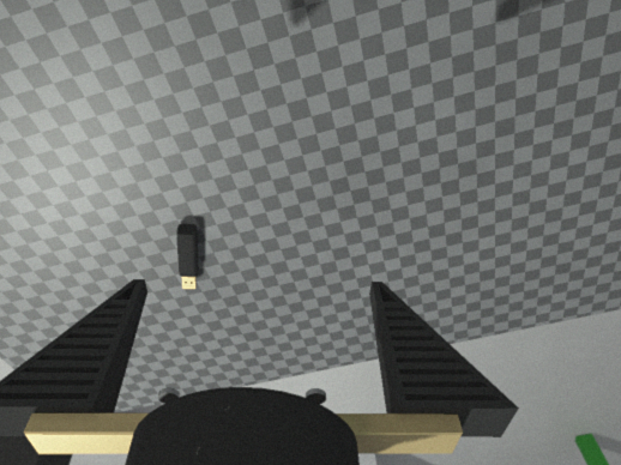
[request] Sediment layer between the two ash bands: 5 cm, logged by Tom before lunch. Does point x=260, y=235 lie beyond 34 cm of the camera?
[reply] no
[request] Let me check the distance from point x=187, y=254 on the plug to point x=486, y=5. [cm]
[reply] 20 cm
